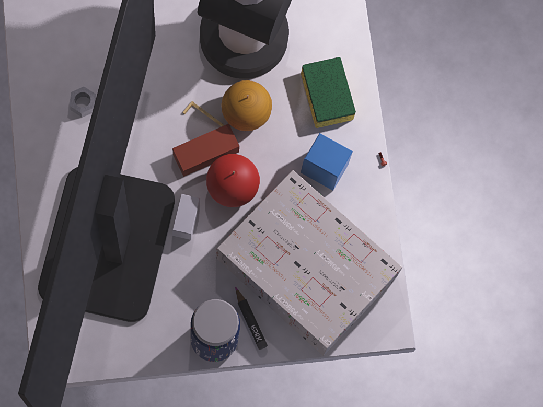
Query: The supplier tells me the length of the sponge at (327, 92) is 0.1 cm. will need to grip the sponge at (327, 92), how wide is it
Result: 0.07 meters.
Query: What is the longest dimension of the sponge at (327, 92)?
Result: It looks closer to 0.1 meters, so I'd double-check that 0.1 cm.
